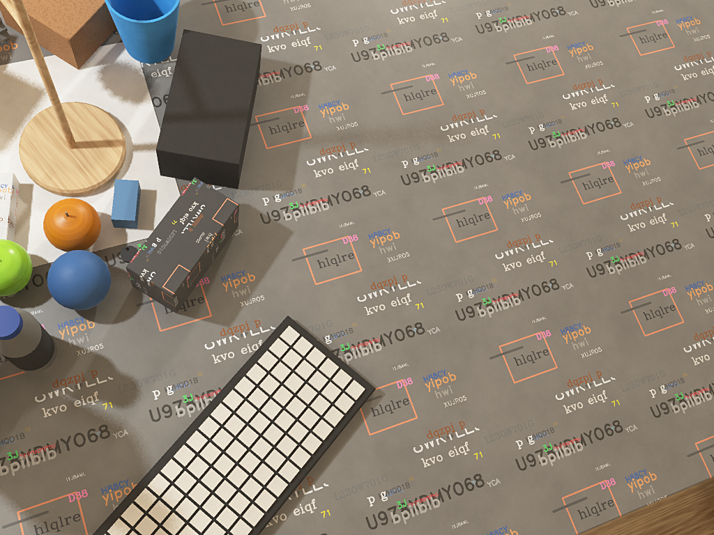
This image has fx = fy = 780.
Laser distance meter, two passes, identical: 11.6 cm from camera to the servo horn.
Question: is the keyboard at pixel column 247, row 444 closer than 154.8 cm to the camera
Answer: Yes.

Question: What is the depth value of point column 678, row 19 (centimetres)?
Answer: 114.2

